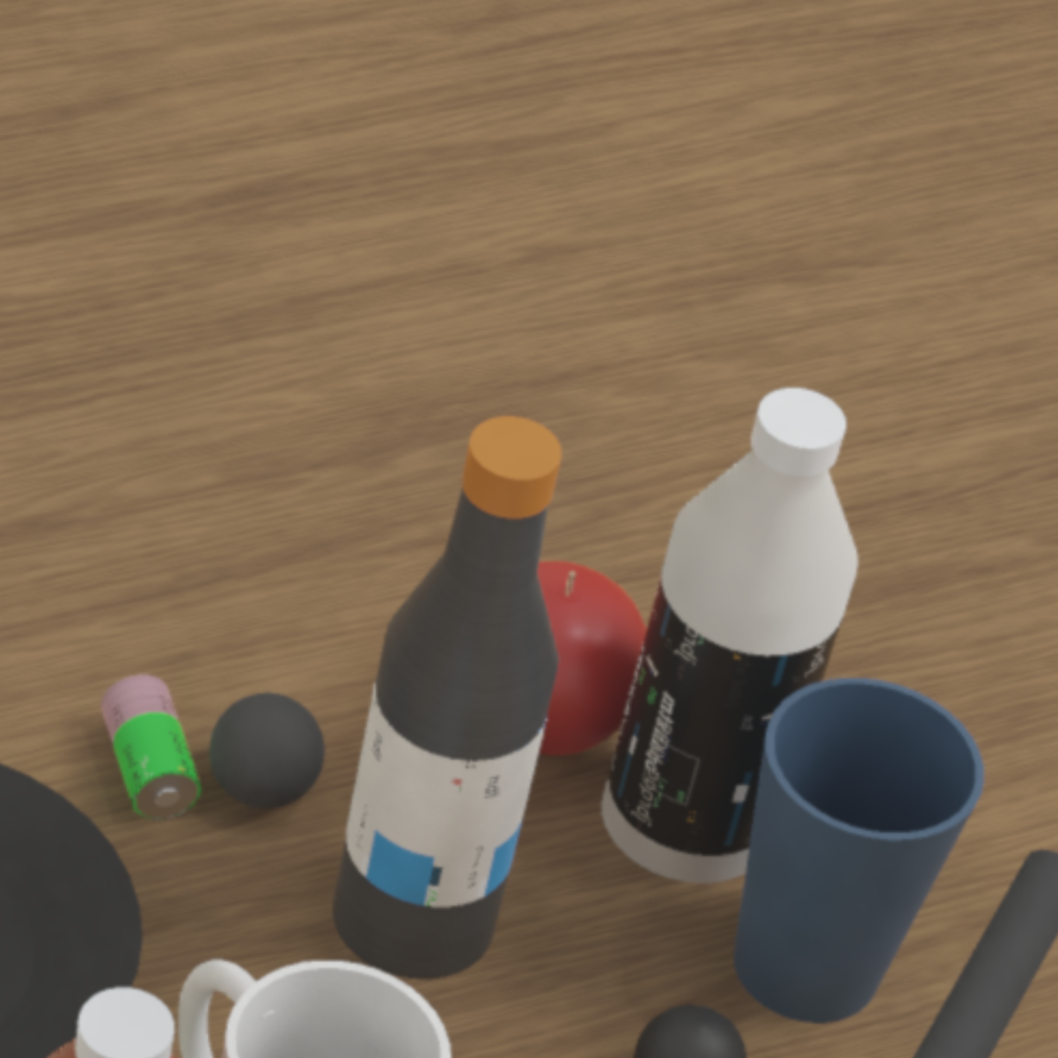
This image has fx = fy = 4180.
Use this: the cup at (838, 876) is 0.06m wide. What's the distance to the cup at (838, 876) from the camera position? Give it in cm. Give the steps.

Physical size = 6.0 cm (as stated)
Edge pixels: (756, 804), (925, 894)
Size in the image = sqrt((925 - 756)^2 + (894 - 804)^2) = 191 px
Depth = focal length * physical size / size in the image = 4180 * 6.0 / 191 = 131.3 cm
